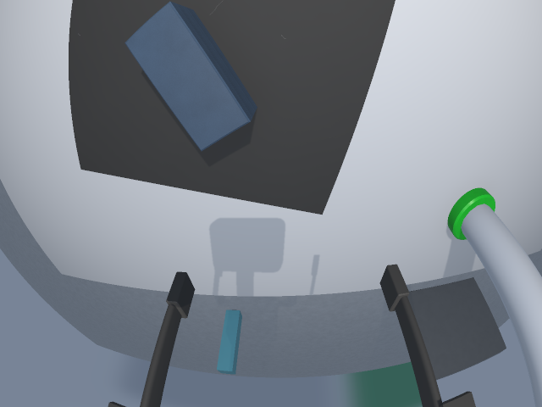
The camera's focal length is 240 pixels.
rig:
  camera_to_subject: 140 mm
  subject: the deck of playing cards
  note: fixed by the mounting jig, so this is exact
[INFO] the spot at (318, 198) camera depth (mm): 283
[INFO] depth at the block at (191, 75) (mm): 156
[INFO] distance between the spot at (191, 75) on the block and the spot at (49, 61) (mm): 250
